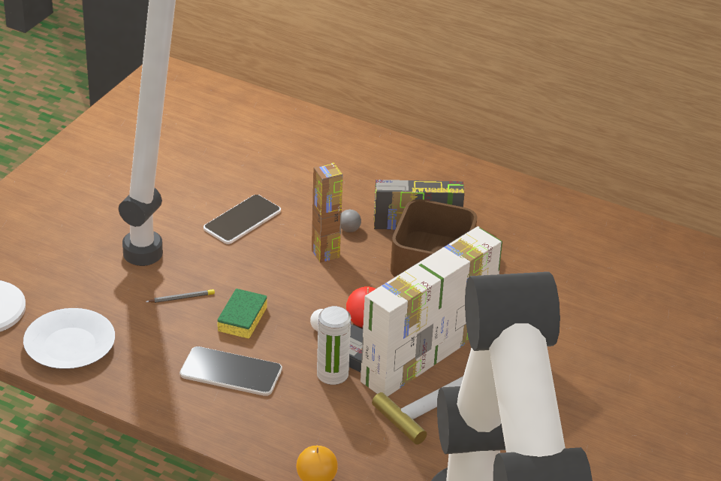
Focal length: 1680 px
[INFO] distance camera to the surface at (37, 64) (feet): 16.3
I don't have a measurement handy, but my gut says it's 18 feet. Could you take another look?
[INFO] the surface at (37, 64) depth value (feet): 16.3
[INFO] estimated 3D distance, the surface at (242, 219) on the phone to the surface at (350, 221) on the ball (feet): 0.7
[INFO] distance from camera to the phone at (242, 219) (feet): 10.3
